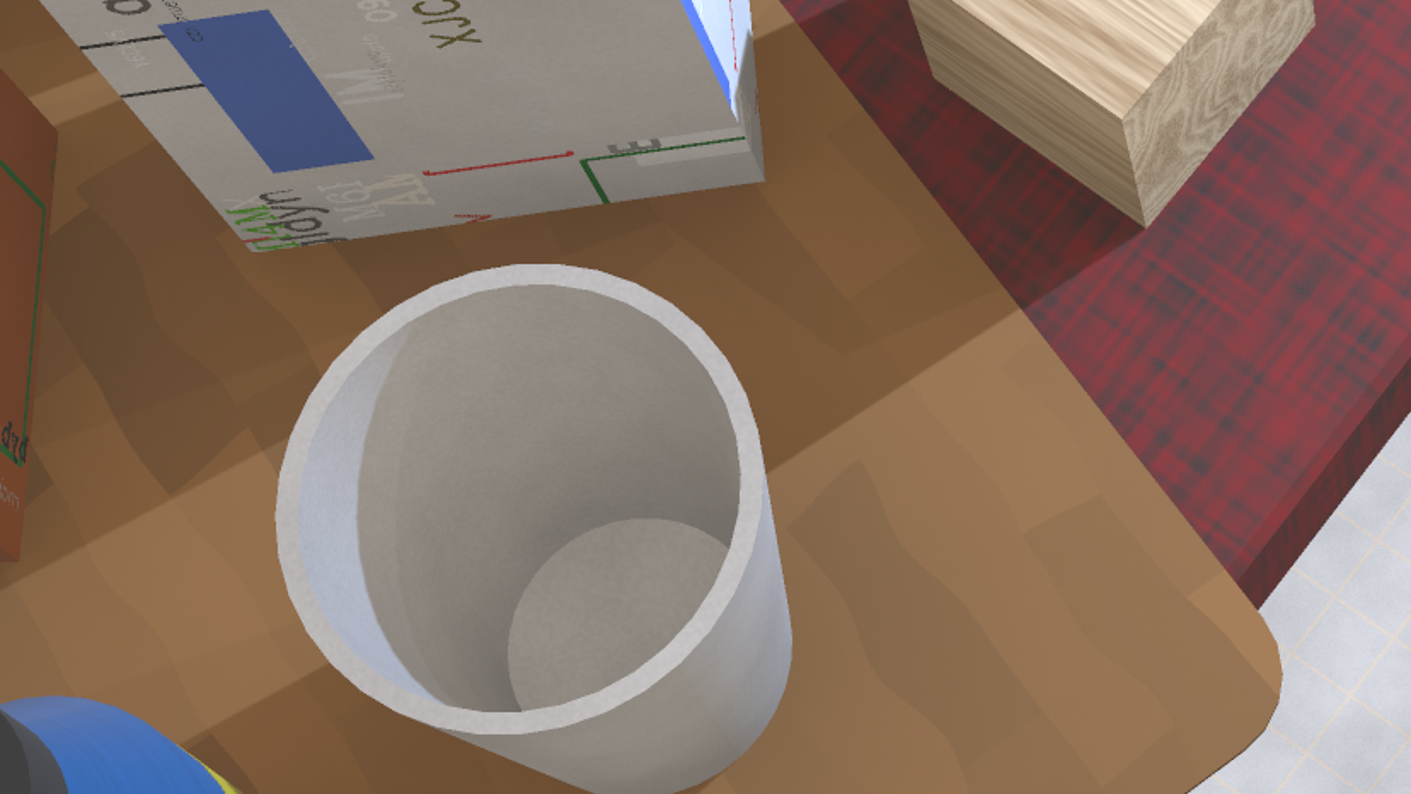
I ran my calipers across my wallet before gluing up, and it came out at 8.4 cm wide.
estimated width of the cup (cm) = 7.4
